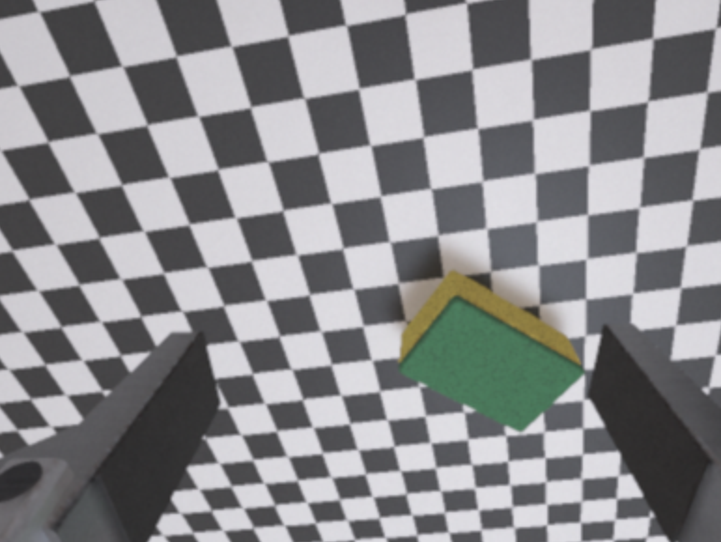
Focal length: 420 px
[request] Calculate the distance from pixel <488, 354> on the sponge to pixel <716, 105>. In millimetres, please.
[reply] 161
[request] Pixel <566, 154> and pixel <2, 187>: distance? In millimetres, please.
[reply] 292
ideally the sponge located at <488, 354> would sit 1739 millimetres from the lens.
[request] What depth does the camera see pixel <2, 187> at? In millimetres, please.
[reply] 247
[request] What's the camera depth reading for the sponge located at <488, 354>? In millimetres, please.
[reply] 216
